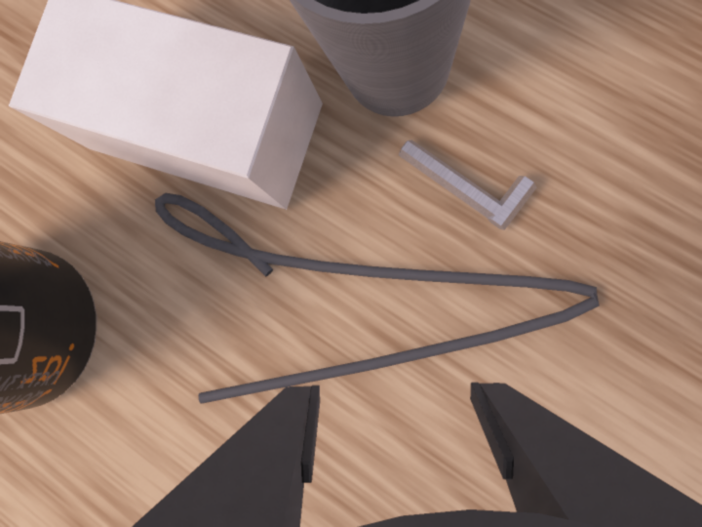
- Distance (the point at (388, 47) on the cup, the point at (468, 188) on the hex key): 8.5 centimeters
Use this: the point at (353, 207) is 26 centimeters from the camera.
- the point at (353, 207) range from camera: 26 centimeters
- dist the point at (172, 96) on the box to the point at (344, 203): 8.2 centimeters
